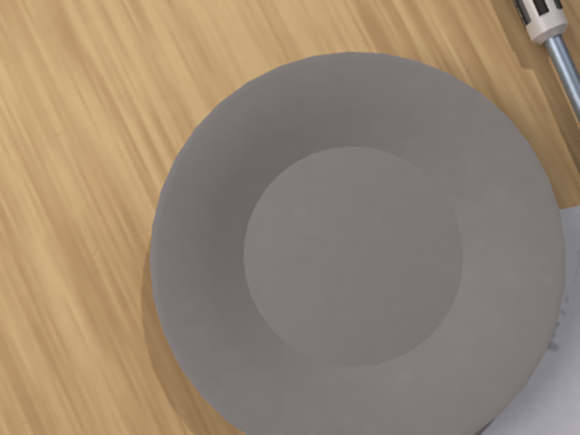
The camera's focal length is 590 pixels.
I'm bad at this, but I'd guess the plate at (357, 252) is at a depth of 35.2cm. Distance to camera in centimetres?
~25.9 centimeters
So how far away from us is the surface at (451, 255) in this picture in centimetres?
~25.9 centimeters
